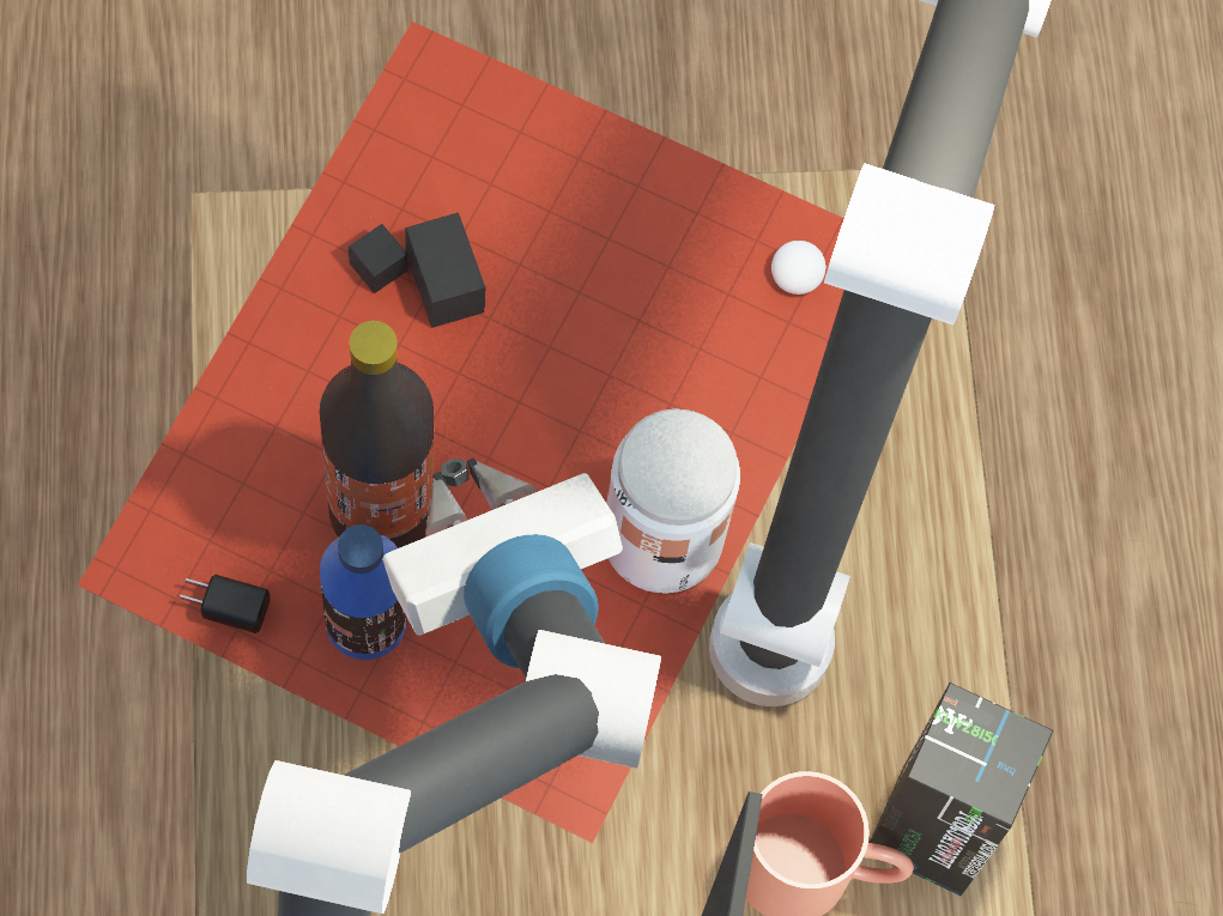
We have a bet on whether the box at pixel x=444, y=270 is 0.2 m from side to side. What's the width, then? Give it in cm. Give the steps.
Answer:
Distance ≈ 216.5 cm
Endpoints: (414, 280), (475, 260)
Size in pixels = √((475 − 414)² + (280 − 260)²) = 64 px
Focal length ≈ 2970 px
Actual size = distance × size in pixels ÷ focal length = 216.5 × 64 ÷ 2970 = 4.7 cm
